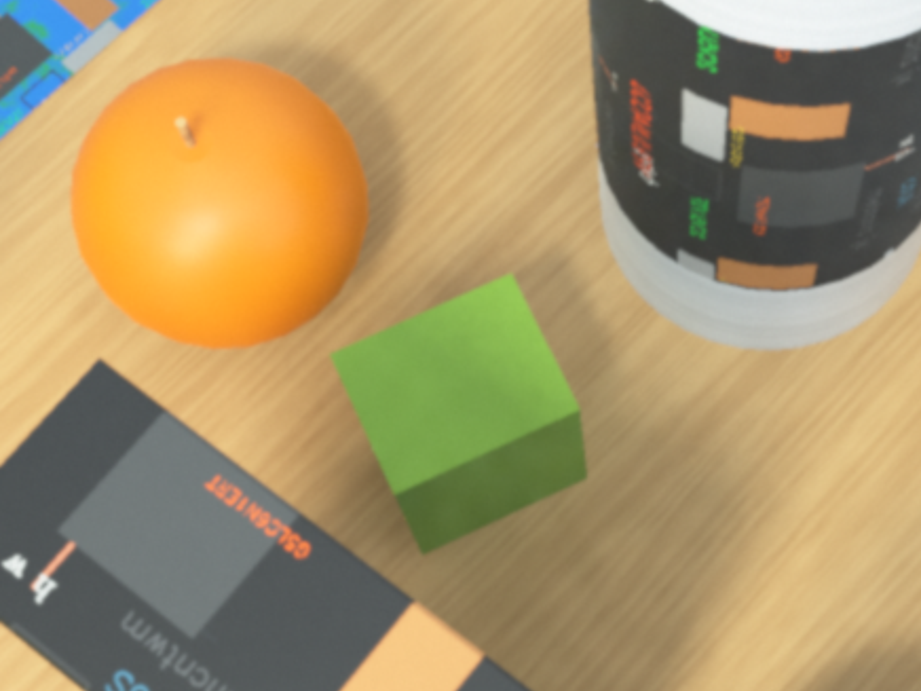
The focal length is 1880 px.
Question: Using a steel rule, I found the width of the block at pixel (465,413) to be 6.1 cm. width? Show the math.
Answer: True size ≈ 6.1 cm (given)
There's nothing to calculate: the width is 6.1 cm.
